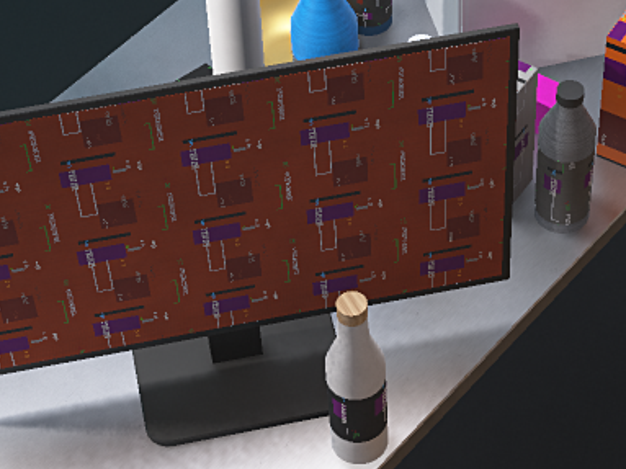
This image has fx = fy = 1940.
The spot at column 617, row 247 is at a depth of 300 cm.
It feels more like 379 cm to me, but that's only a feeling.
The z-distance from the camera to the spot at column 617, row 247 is 300 cm.
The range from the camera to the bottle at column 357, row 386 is 191 cm.
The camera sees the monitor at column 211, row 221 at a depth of 191 cm.
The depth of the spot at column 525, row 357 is 287 cm.
